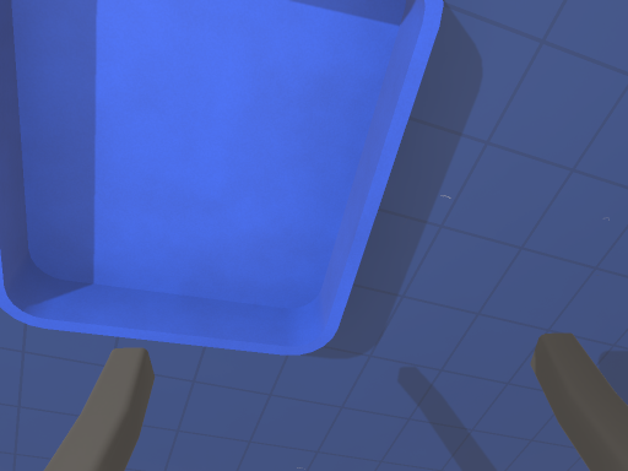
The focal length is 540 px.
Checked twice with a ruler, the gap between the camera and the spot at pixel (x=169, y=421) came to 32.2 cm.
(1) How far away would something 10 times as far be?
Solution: 322 cm
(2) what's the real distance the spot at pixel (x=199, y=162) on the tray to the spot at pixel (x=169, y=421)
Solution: 17.4 cm
